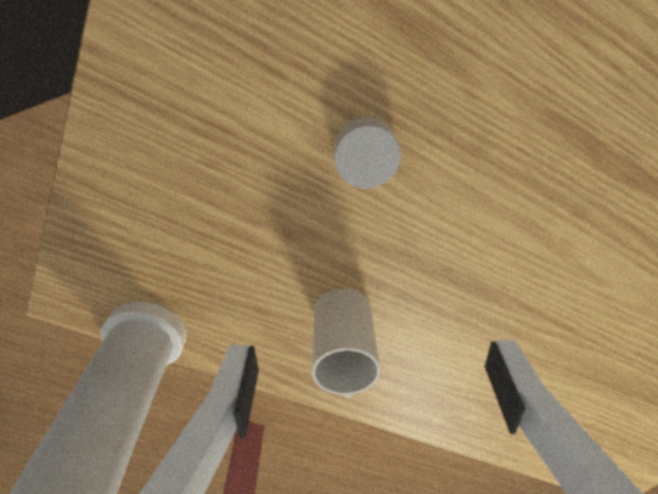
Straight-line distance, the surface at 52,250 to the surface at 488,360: 44.4 centimeters.
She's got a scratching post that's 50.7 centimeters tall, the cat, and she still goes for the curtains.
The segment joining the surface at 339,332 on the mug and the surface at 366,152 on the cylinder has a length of 17.5 centimeters.
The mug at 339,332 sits 39.6 centimeters from the camera.
